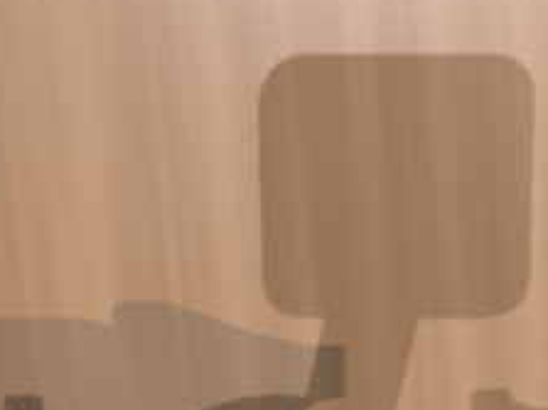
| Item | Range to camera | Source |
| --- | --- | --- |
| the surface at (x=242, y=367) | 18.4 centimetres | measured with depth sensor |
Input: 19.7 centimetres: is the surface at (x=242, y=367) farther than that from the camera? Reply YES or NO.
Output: NO.
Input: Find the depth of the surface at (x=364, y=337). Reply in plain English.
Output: That's 18.1 centimetres.
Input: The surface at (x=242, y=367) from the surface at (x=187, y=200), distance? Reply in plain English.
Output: 3 centimetres
